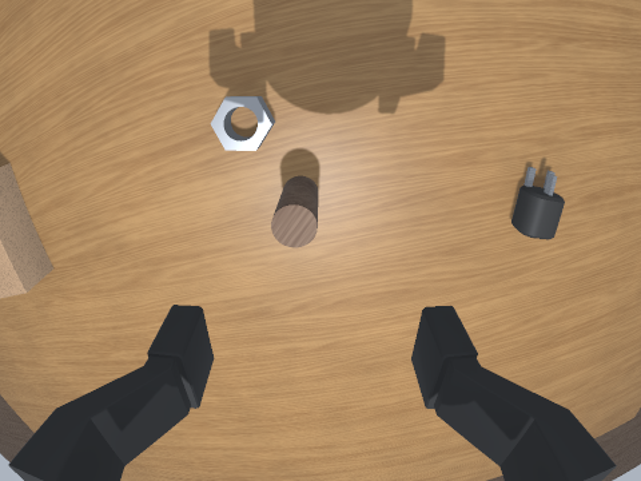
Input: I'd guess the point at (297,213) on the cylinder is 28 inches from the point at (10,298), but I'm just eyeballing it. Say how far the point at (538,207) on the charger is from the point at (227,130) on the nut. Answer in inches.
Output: 9.7
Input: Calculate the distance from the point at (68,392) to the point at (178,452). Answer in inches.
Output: 7.8
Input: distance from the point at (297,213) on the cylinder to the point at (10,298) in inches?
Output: 16.9
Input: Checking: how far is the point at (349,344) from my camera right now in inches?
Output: 13.3
